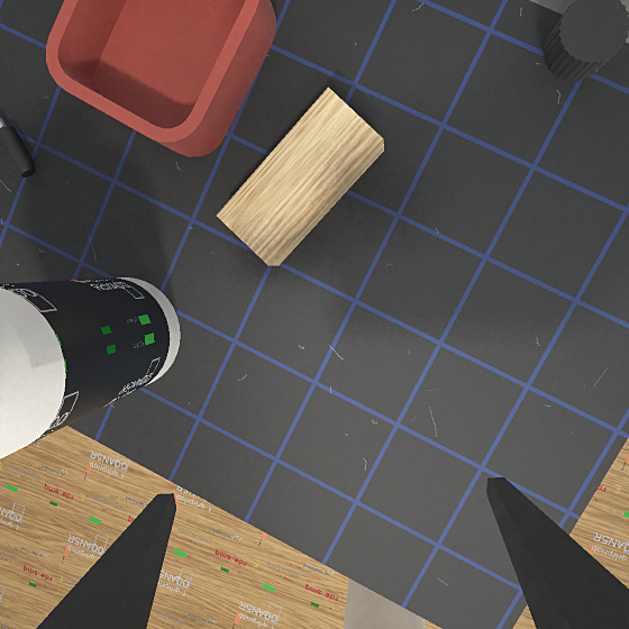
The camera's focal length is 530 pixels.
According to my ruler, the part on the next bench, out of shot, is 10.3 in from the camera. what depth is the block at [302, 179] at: Looks like 10.2 in.
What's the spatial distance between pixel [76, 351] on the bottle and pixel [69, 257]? Straight line: 5 in.
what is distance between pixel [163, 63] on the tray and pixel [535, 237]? It comes to 8.6 in.
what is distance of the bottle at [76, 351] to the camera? About 8 in from the camera.
